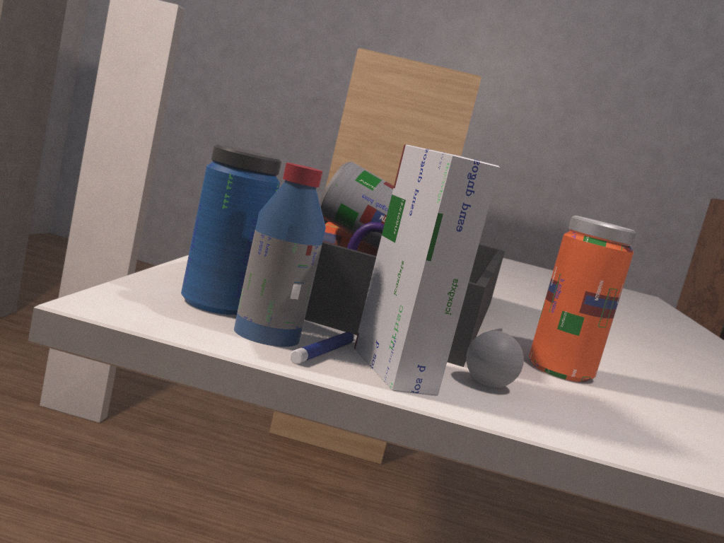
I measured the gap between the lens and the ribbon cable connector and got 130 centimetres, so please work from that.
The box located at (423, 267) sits 53.8 centimetres from the camera.
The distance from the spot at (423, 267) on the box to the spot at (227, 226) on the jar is 18.6 centimetres.
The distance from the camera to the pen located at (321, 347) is 59.1 centimetres.
